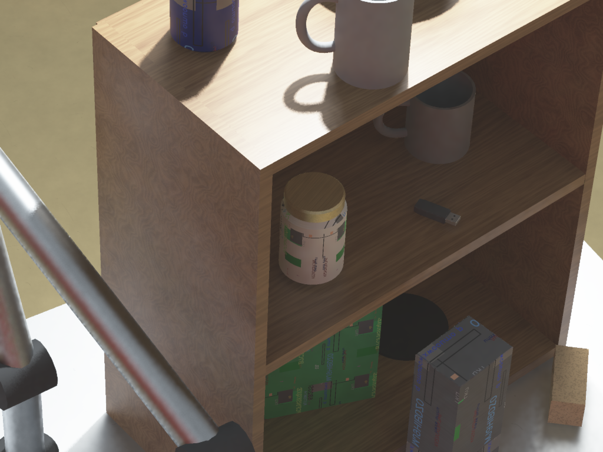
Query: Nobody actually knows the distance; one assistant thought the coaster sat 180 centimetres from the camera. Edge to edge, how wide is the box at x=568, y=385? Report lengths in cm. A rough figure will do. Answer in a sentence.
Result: I'd estimate 4 centimetres.
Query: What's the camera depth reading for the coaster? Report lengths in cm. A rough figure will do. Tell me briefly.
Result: 266 centimetres, roughly.
